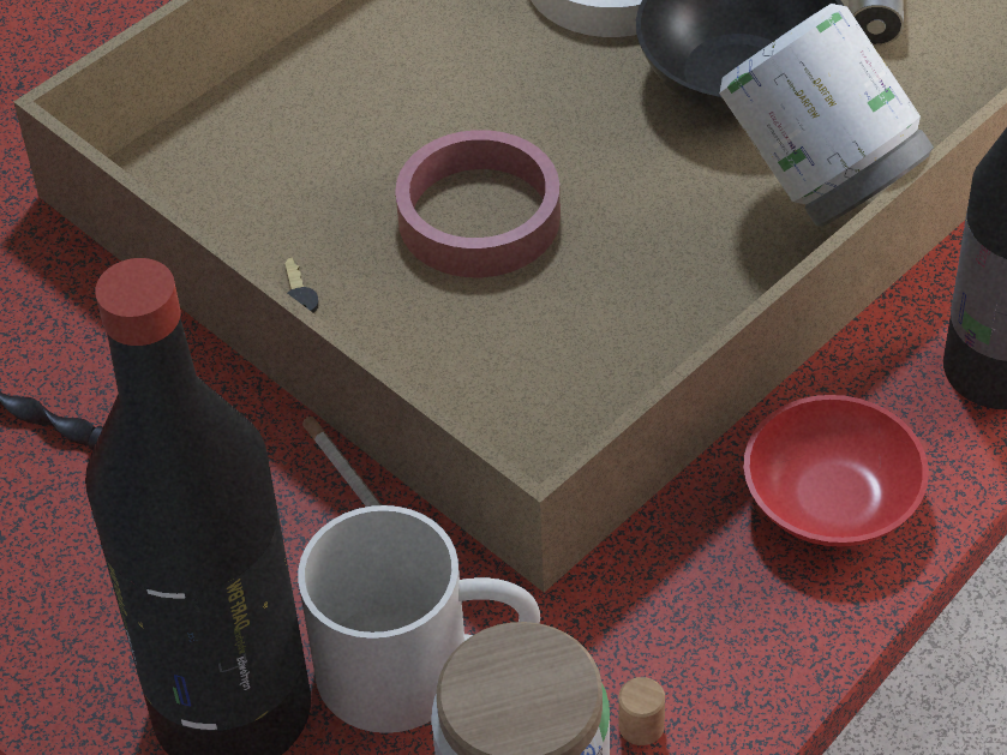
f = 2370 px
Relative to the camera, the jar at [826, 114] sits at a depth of 1.24 m.
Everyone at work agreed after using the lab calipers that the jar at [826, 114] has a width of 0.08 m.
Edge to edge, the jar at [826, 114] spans 0.08 m.
